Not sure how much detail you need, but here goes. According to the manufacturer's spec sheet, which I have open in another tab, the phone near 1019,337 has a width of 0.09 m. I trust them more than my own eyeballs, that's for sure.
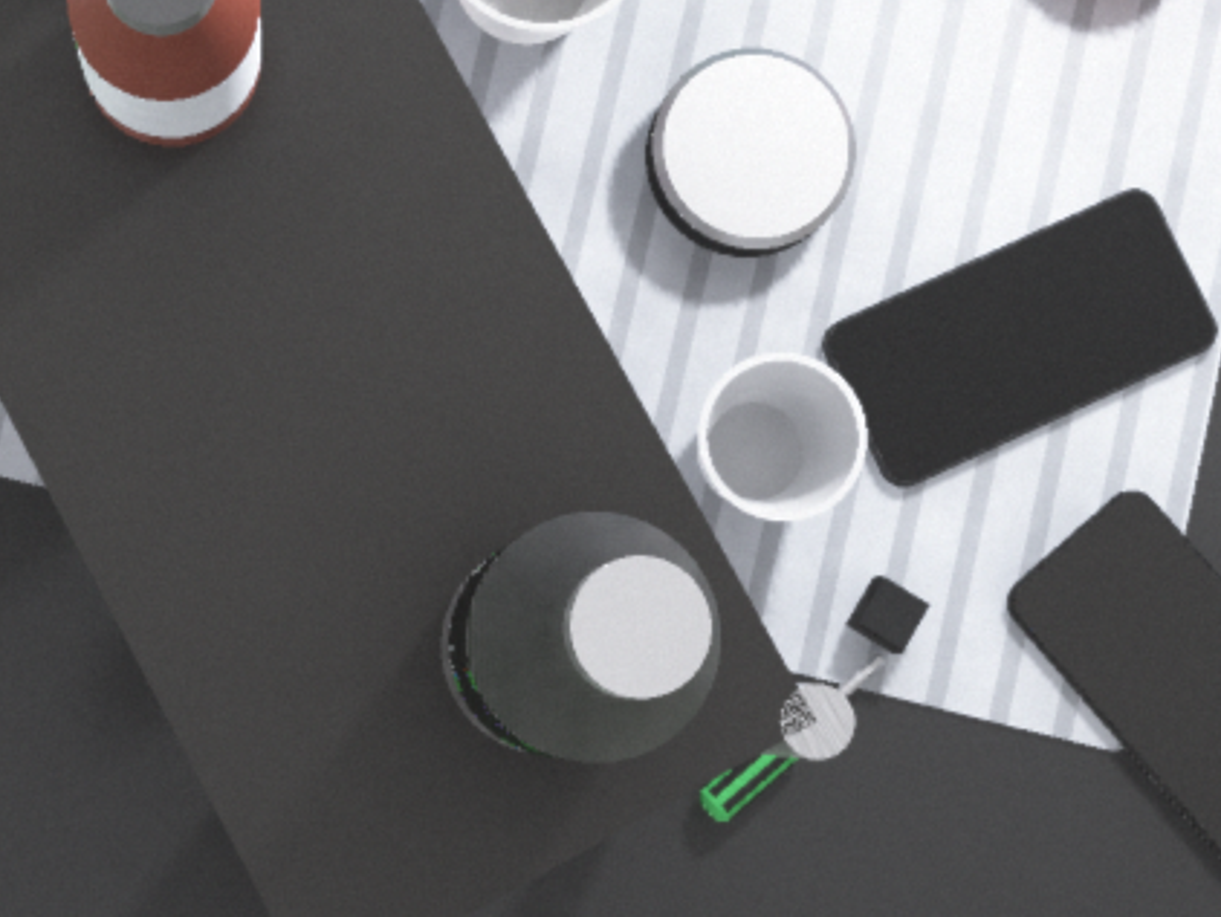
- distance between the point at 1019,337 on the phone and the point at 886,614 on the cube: 0.16 m
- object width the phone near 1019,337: 0.09 m
